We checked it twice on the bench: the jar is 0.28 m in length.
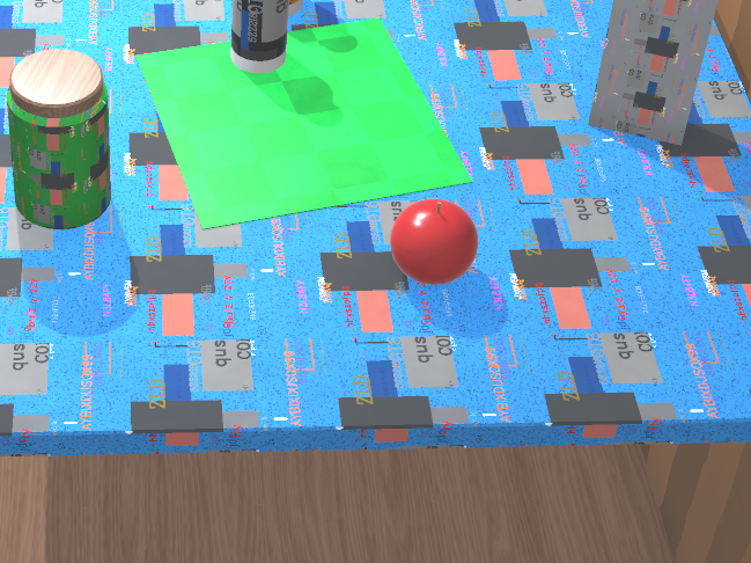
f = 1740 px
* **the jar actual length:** 0.28 m
